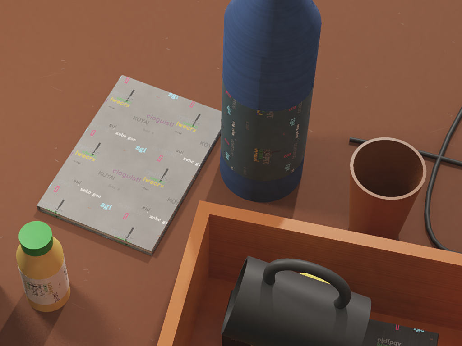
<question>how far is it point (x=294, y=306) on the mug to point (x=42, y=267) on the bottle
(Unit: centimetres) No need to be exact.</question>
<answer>About 25 cm.</answer>
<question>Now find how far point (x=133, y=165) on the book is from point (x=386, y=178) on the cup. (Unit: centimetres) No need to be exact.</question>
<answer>About 27 cm.</answer>
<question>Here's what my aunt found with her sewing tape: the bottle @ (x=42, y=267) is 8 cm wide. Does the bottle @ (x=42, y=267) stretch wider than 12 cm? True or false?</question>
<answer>false</answer>
